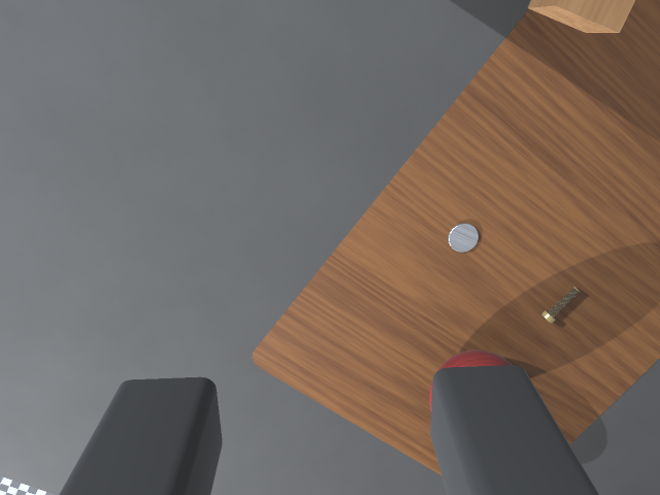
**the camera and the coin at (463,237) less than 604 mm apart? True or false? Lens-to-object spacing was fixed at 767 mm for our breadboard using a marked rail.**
true

